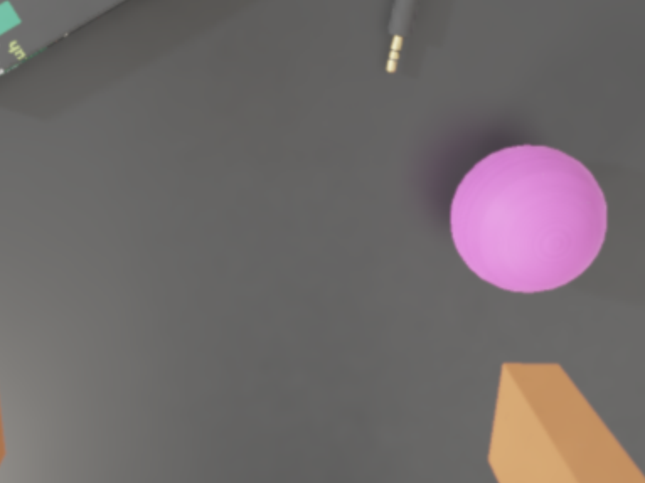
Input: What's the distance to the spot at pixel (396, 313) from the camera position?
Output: ~33.8 centimeters.
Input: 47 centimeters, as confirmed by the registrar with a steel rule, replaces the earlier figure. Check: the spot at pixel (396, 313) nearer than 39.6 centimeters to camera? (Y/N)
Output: N.
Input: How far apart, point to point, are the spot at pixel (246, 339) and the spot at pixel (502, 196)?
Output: ~18.2 centimeters.
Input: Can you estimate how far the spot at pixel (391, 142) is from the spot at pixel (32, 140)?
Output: ~20.5 centimeters.
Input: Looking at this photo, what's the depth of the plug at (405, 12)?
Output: ~39.5 centimeters.
